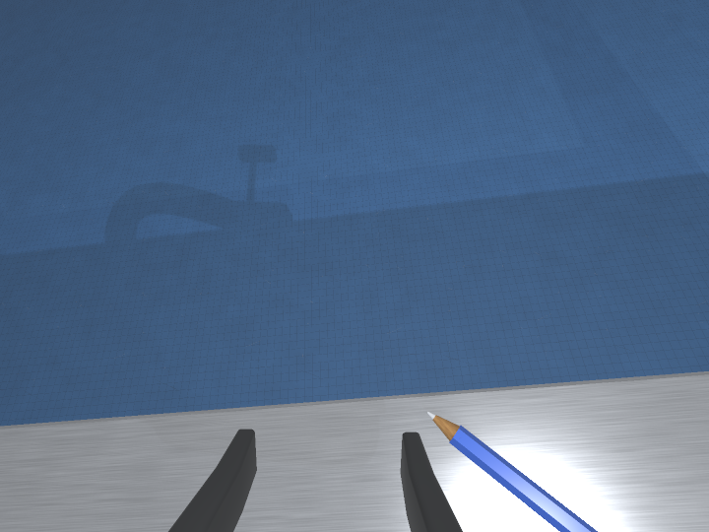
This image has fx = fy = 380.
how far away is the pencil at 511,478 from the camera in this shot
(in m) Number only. 0.175
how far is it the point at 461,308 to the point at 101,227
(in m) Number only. 1.088
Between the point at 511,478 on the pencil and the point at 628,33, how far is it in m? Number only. 1.646
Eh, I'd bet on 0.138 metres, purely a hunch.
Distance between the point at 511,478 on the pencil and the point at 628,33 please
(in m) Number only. 1.646
